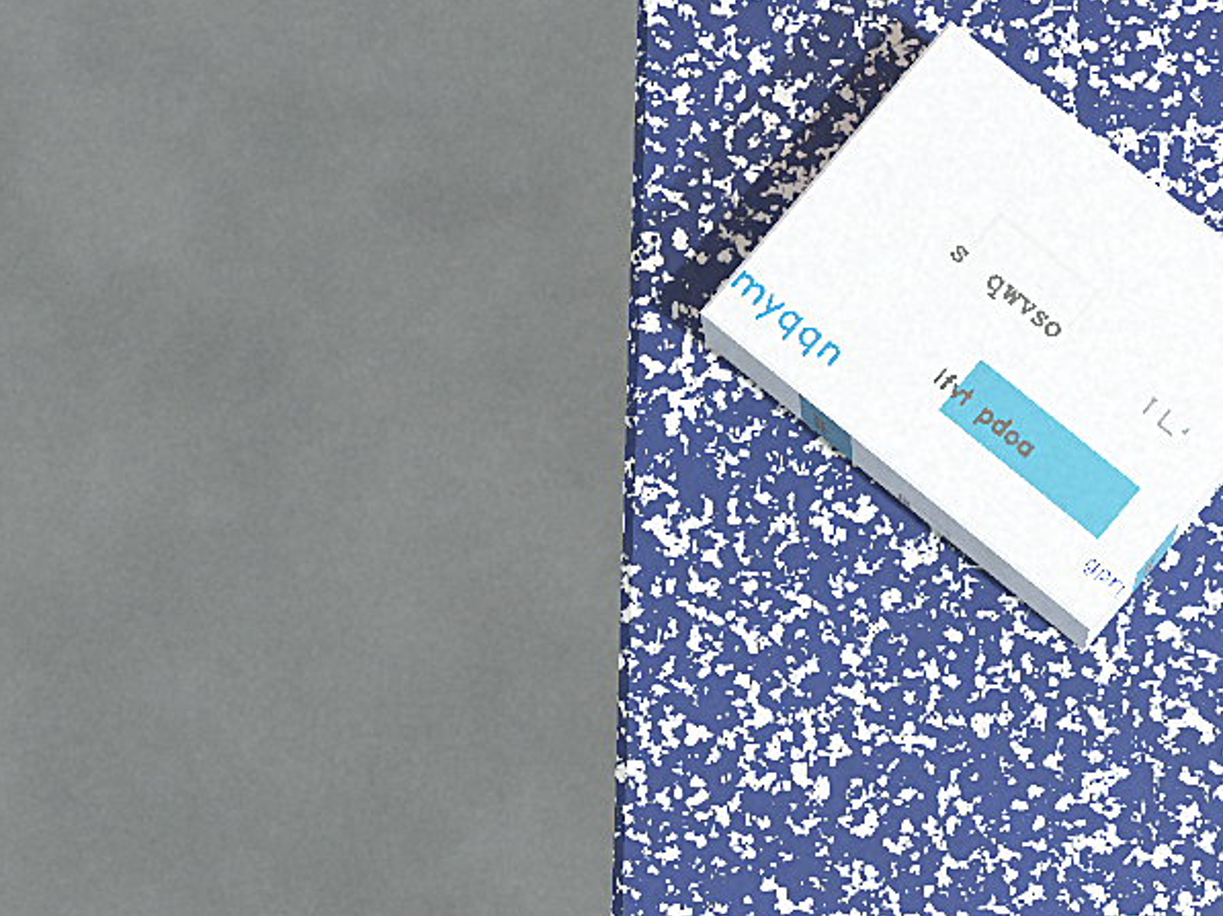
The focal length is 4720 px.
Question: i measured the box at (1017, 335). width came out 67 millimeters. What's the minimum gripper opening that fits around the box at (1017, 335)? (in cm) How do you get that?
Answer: Physical size: about 6.7 cm, as given
So the width is 6.7 cm.
